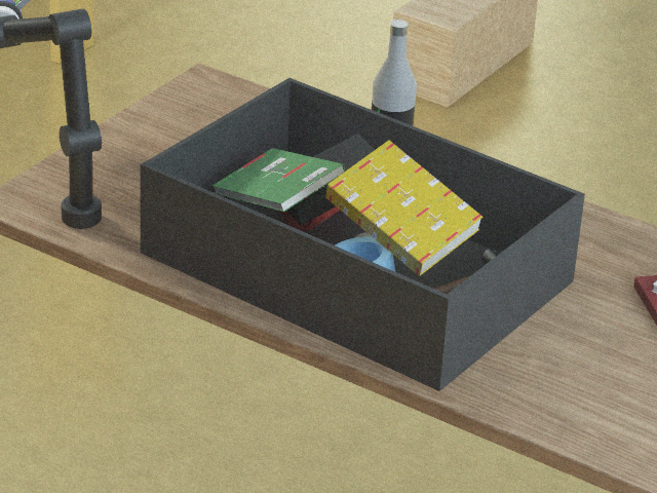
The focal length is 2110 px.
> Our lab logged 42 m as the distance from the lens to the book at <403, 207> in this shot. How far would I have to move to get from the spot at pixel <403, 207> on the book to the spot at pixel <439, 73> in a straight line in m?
2.4 m
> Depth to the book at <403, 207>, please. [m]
42 m can't be right. It looks like about 3.3 m.
